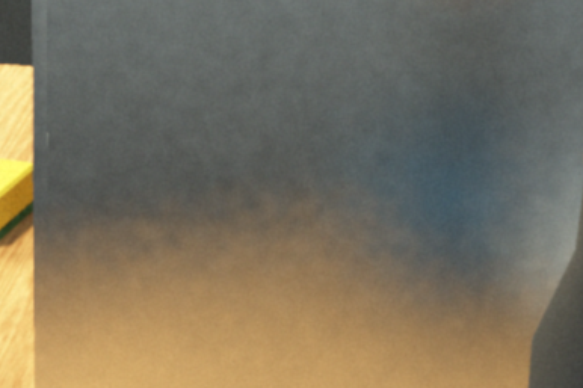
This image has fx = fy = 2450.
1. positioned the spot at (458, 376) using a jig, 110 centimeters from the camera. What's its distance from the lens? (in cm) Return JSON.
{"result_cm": 110}
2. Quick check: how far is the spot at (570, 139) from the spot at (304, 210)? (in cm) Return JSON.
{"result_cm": 12}
